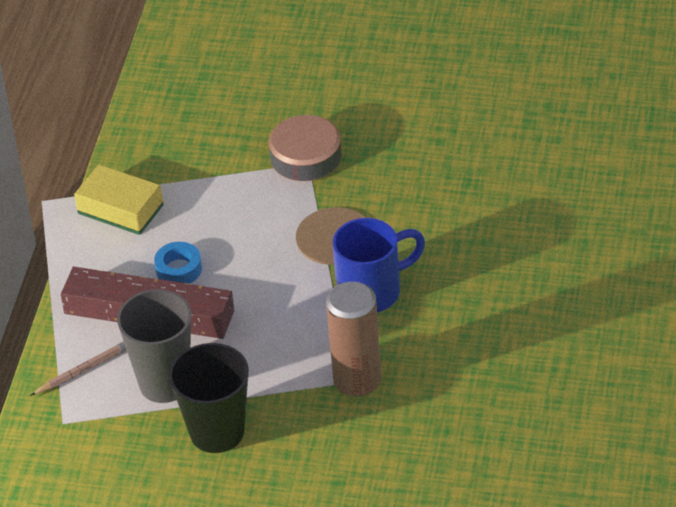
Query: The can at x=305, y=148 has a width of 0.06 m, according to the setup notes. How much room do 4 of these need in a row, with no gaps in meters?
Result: That comes to 0.24 m.
